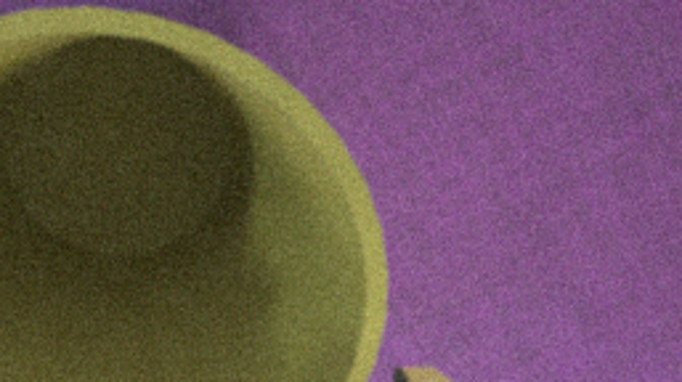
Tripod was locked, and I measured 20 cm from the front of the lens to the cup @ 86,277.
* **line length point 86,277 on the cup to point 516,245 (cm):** 12
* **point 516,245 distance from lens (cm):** 24
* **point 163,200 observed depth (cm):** 21
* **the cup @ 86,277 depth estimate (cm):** 20
